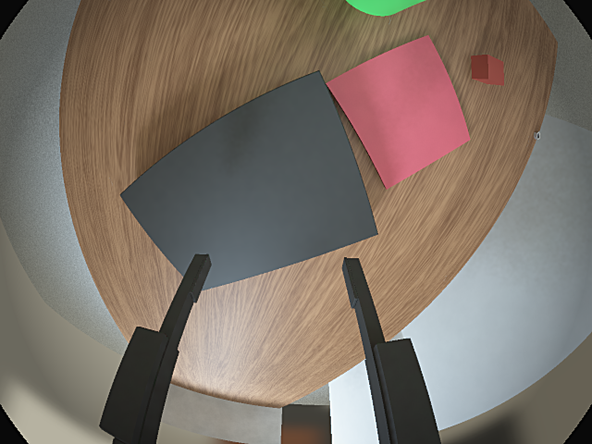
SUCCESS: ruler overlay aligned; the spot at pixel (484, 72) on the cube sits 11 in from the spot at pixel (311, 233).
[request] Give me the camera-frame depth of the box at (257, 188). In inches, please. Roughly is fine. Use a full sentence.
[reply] The depth of the box at (257, 188) is 8 in.
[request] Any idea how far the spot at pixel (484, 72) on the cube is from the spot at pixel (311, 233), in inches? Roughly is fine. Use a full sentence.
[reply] The vector from the spot at pixel (484, 72) on the cube to the spot at pixel (311, 233) has a length of 11 in.
